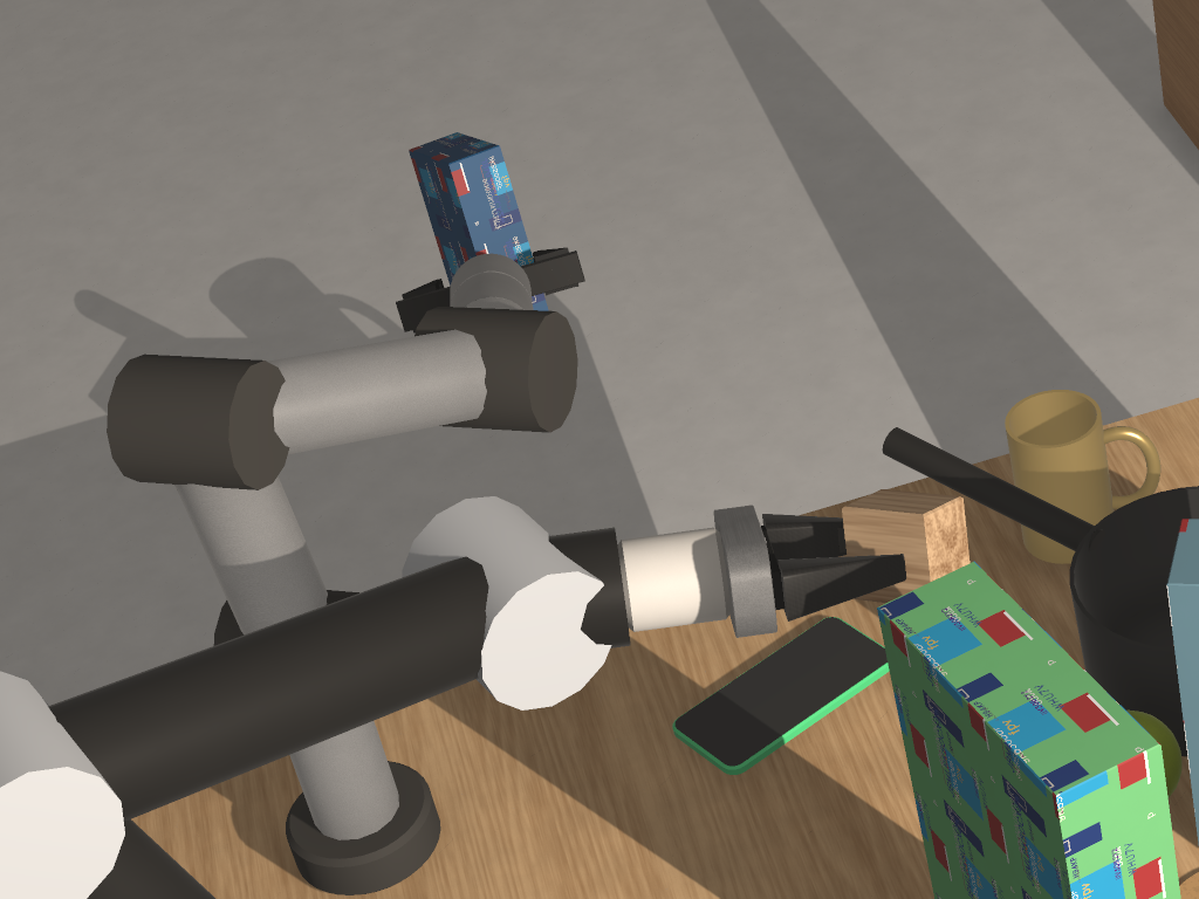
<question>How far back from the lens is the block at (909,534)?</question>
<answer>about 5.9 feet</answer>
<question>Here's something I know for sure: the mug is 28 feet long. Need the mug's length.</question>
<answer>Roughly 0.4 feet. The 28 feet figure must have the wrong number or unit.</answer>
